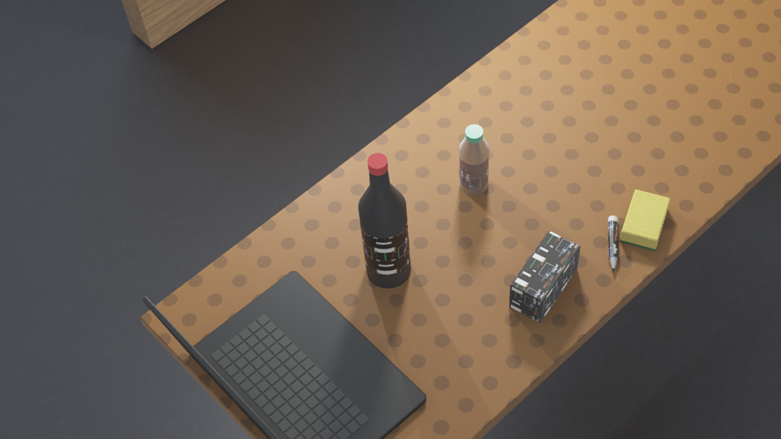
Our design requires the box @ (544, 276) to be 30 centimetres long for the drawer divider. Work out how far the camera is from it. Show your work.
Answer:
Physical size: about 14.2 cm
Endpoints: (519, 312), (568, 240)
Apparent size = sqrt((568 - 519)^2 + (312 - 240)^2) = 87 px
Focal length: about 1170 px
Distance from the camera = focal length * physical size / apparent size = 1170 * 14.2 / 87 = 191.0 cm
